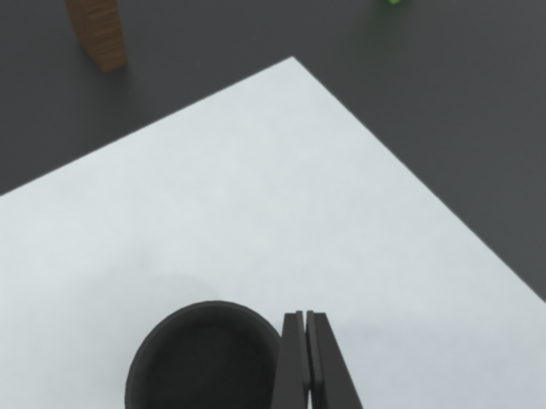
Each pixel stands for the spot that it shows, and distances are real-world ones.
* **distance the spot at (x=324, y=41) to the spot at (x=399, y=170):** 167 centimetres
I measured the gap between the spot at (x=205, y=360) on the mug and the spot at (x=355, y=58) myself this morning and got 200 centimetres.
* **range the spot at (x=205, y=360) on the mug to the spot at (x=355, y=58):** 200 centimetres
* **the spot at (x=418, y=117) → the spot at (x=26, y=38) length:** 186 centimetres
